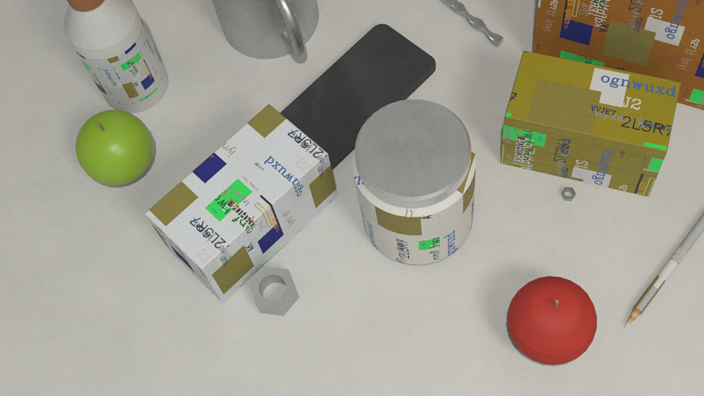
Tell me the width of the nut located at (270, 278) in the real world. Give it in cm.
Approximately 3.2 cm.
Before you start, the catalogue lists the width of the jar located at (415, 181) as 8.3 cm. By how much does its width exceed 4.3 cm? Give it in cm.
4 cm.
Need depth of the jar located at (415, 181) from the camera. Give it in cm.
Approximately 64.4 cm.
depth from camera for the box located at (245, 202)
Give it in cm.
Approximately 69.6 cm.
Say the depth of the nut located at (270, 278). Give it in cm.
Approximately 73.4 cm.
